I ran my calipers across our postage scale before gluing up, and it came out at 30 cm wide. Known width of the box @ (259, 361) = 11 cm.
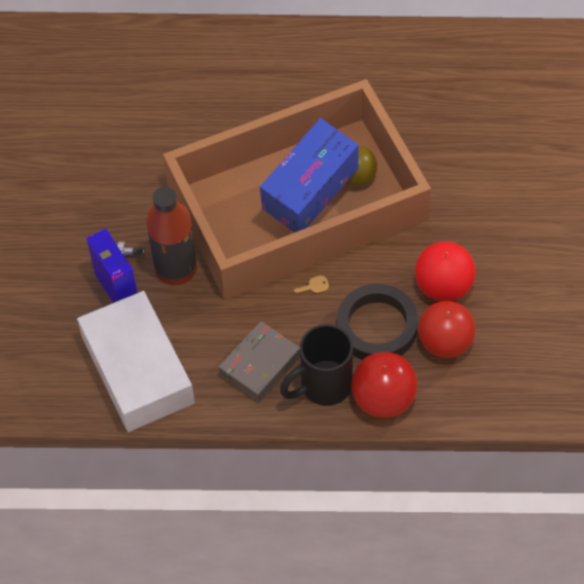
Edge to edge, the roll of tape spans 13 cm.
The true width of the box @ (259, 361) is 11 cm.
